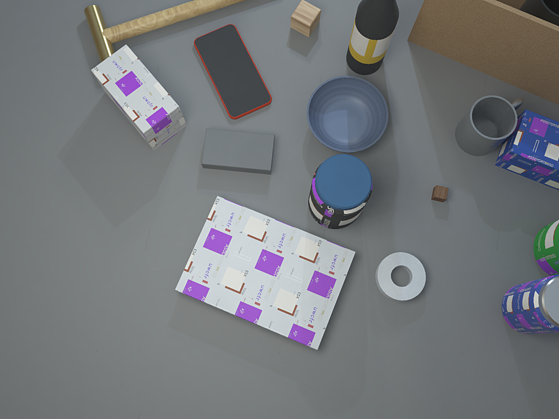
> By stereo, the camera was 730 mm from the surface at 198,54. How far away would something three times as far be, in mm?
2190 mm
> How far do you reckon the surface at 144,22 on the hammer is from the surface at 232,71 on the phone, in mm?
120 mm
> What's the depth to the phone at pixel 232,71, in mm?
719 mm
